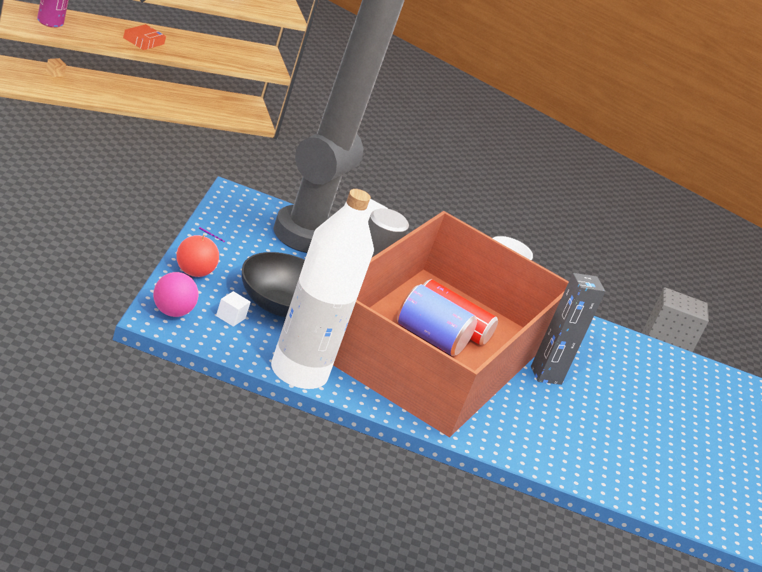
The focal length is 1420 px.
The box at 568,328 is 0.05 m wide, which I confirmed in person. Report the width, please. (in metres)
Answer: 0.05 m
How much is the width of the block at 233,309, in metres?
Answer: 0.04 m
